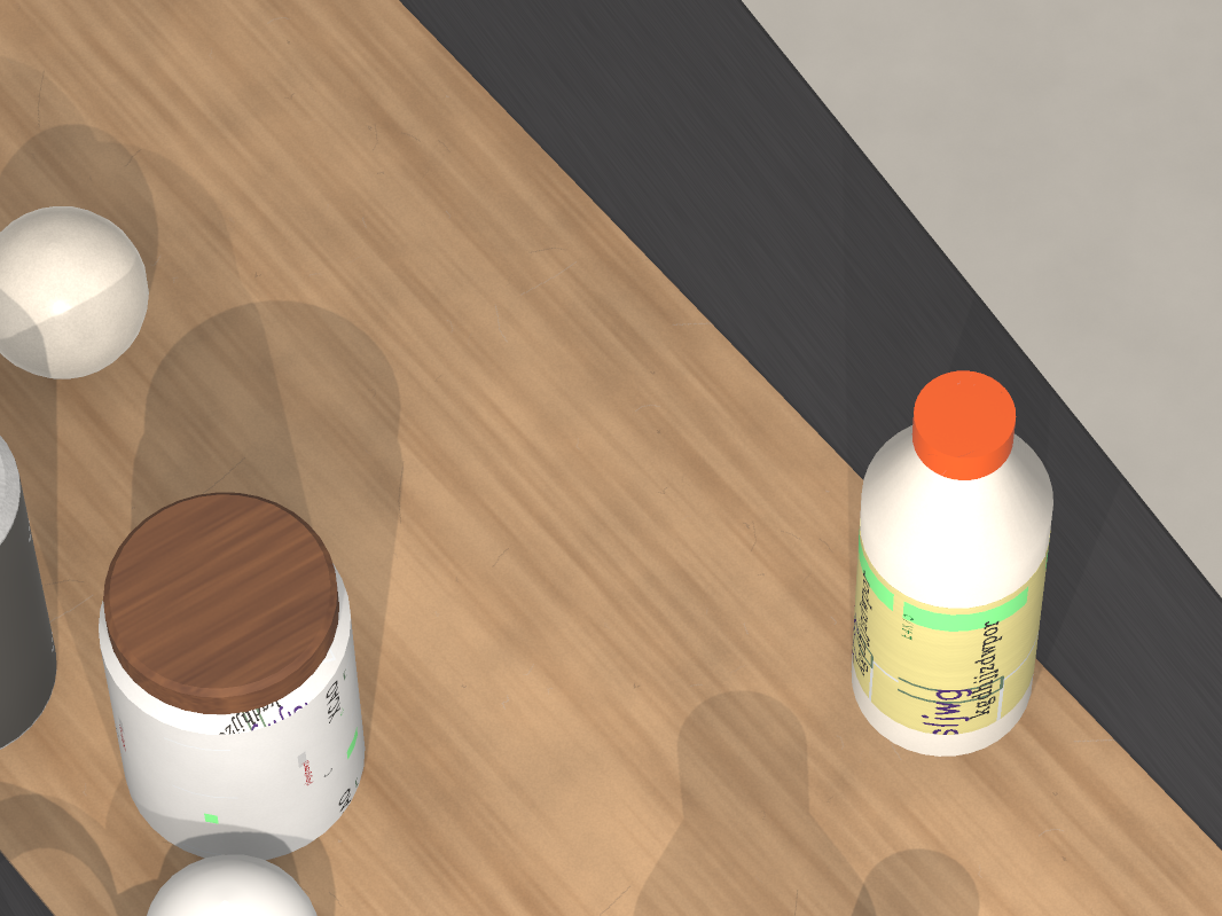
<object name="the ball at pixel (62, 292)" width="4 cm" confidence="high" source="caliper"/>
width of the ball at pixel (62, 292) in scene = 4 cm.
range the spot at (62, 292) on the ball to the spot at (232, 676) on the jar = 14 cm.
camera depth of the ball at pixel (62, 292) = 128 cm.
